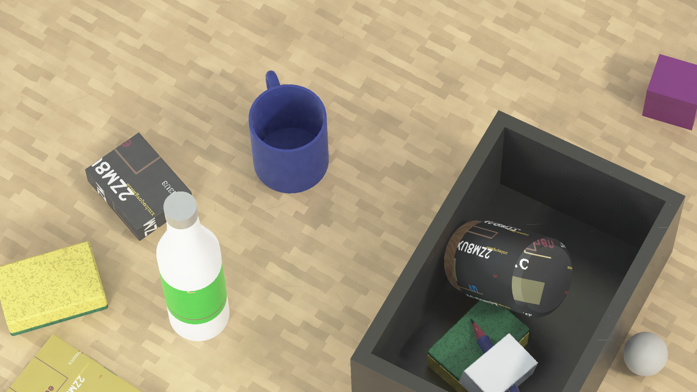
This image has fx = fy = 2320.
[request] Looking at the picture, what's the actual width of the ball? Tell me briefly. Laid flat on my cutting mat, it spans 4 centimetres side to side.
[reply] 4 centimetres
